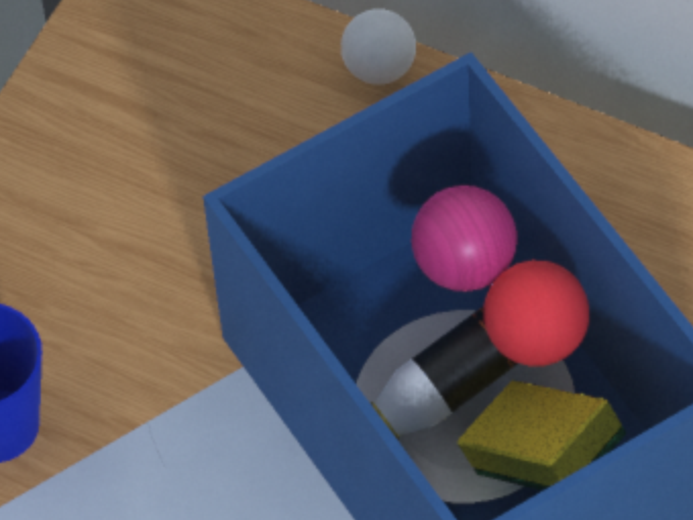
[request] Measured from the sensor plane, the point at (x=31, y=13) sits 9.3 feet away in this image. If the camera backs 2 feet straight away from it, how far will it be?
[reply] It works out to 11.3 feet.
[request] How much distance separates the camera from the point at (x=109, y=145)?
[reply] It's 8.5 feet away.
